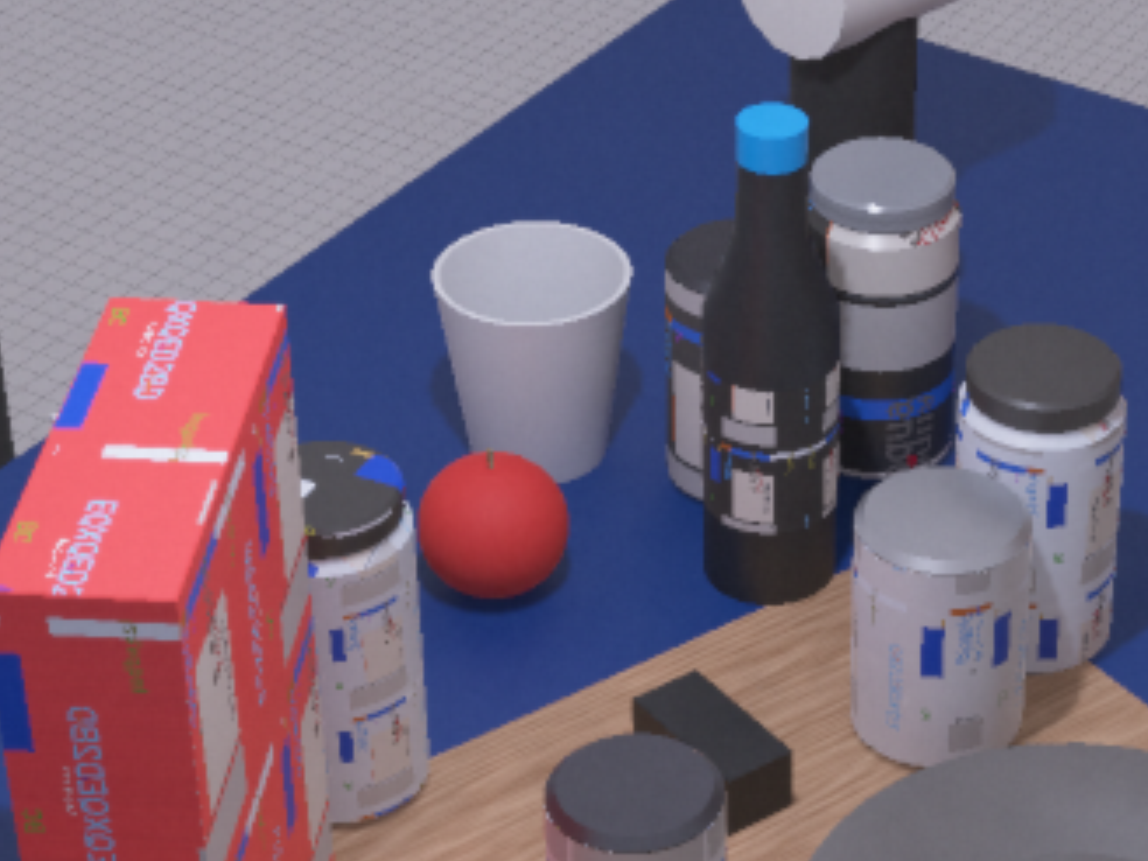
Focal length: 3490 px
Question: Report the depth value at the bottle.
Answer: The camera is separated from the bottle by 1.49 m.

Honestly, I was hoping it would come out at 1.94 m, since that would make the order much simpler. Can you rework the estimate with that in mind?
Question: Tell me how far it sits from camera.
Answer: The distance between the lens and the bottle is 1.49 m.

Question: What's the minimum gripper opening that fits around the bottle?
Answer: The physical width of the bottle comes out to 0.06 m.

